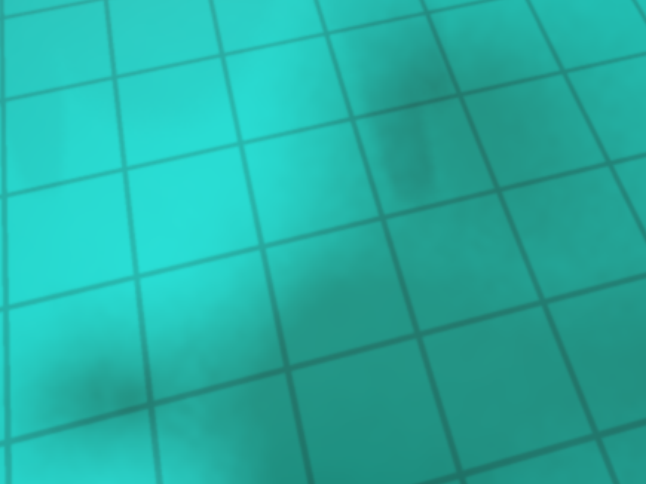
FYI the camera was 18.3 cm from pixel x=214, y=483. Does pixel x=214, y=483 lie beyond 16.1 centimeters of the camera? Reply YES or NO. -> YES
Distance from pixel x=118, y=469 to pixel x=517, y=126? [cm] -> 18 centimeters
